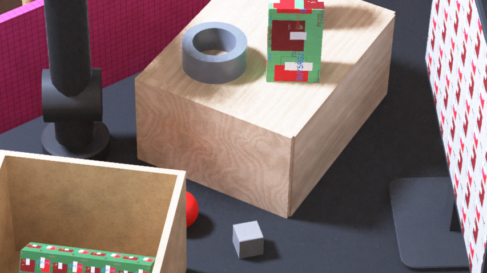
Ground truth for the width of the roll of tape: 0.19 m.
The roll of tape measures 0.19 m across.
